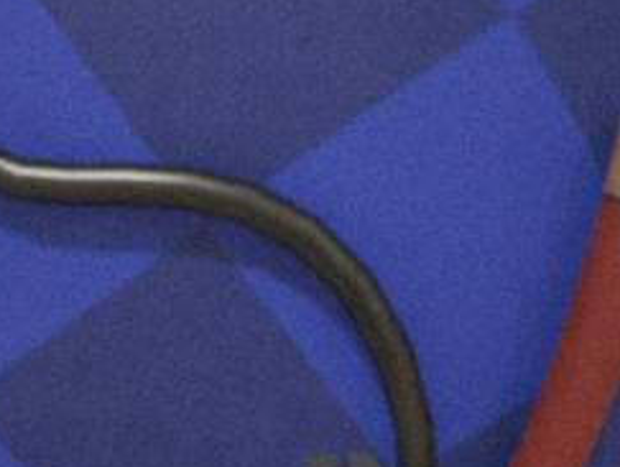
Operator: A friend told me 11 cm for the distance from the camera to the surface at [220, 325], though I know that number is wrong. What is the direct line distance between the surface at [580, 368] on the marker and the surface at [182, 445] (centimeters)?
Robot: 6.3
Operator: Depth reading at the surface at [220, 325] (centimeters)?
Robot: 9.9
